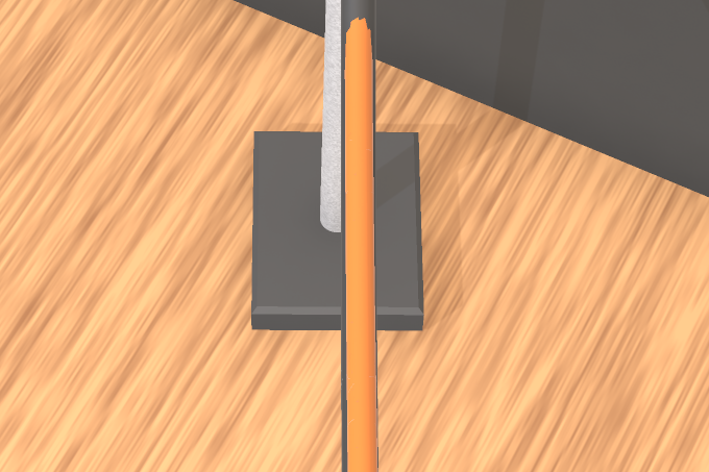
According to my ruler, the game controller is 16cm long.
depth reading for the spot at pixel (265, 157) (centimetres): 91
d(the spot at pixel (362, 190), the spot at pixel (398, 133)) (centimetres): 29.4
